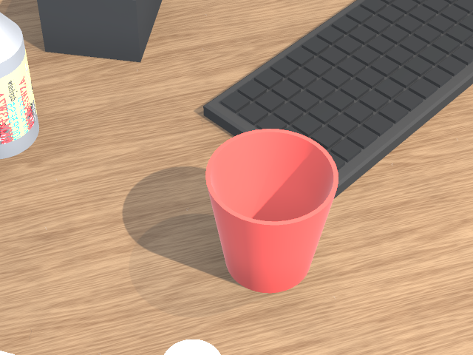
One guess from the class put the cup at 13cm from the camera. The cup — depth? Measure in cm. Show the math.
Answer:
Actual span ≈ 7.8 cm
Opposite edges: (207, 188), (323, 228)
Span in pixels = √((323 − 207)² + (228 − 188)²) = 123 px
Focal length ≈ 1030 px
Distance = focal length × actual span ÷ span in pixels = 1030 × 7.8 ÷ 123 = 65.3 cm
